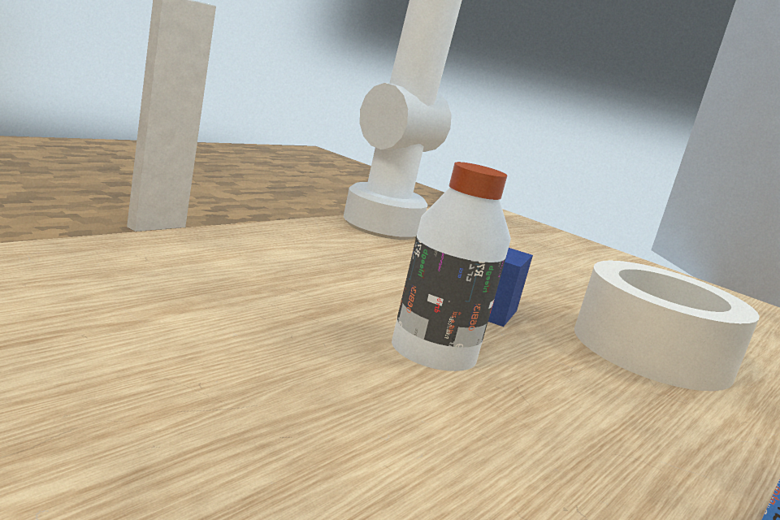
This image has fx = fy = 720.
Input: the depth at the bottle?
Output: 0.385 meters.
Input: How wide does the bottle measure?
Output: 0.05 meters.
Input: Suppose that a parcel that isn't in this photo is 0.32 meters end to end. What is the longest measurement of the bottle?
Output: 0.115 meters.
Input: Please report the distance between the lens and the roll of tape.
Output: 0.448 meters.
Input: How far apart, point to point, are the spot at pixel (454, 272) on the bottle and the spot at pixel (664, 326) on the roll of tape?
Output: 0.155 meters.
